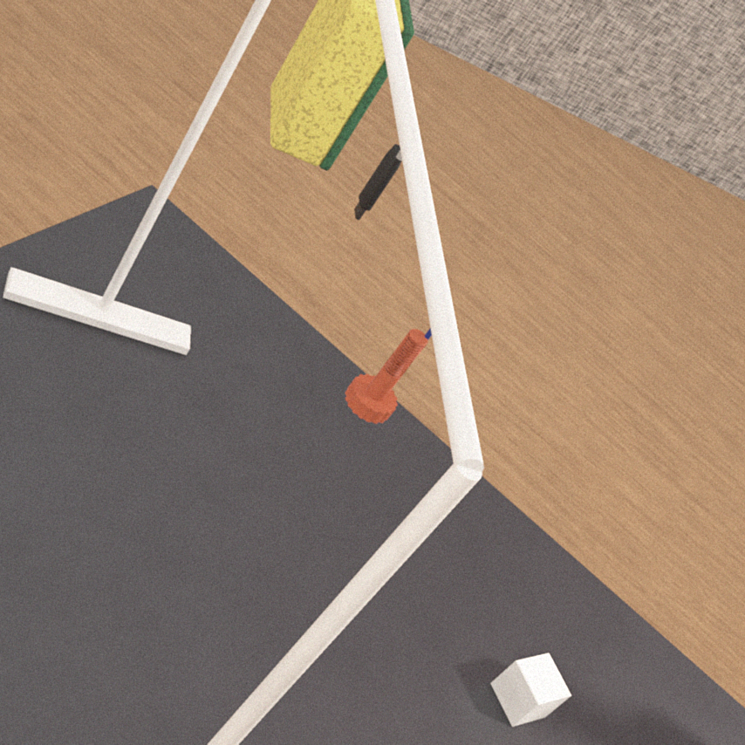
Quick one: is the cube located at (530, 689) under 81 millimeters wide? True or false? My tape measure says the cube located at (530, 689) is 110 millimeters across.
false

